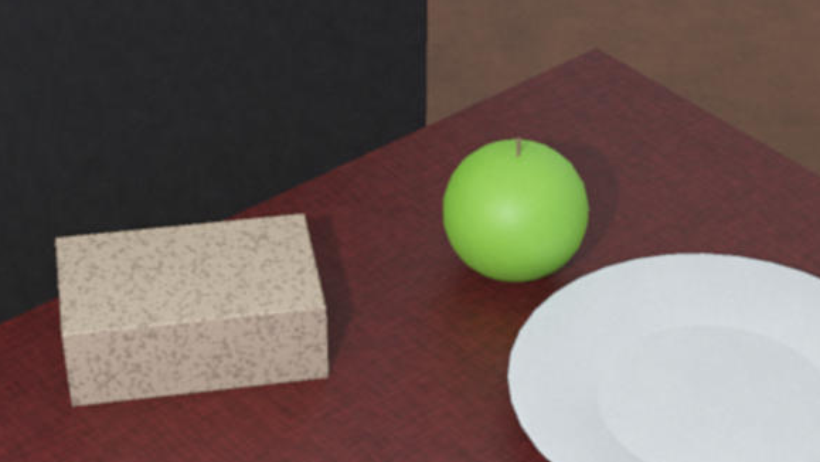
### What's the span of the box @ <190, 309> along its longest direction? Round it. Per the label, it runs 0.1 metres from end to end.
0.1 metres.

